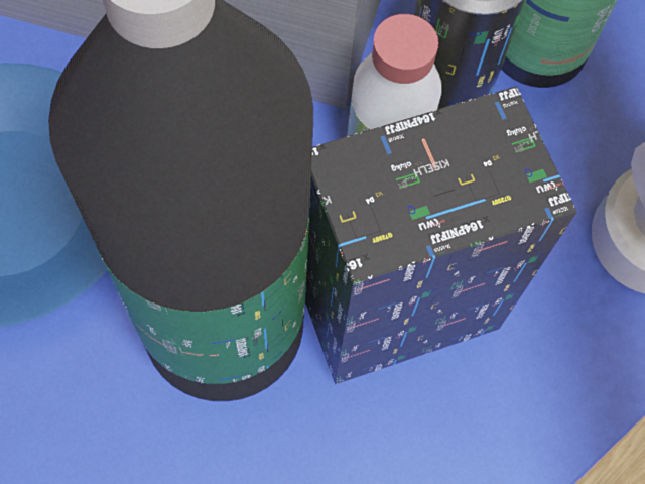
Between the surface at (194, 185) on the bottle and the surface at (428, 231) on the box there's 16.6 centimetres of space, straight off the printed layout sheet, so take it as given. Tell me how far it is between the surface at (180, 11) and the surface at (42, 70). 46.8 centimetres
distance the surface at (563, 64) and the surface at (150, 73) 49.3 centimetres
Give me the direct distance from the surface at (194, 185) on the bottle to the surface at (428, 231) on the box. 16.6 centimetres
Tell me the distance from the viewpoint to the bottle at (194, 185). 41.3 centimetres
